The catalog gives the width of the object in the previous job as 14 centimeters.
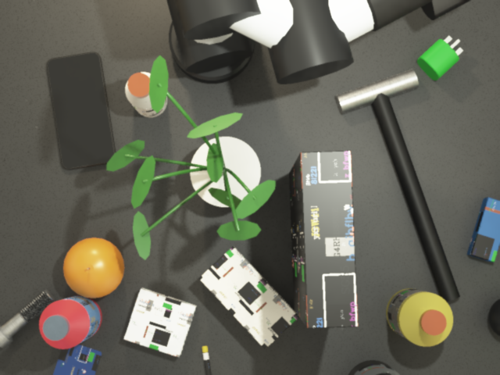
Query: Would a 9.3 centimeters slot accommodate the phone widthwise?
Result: Yep
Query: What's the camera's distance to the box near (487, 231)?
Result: Around 126.4 centimeters
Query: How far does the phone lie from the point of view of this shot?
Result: Around 129.3 centimeters
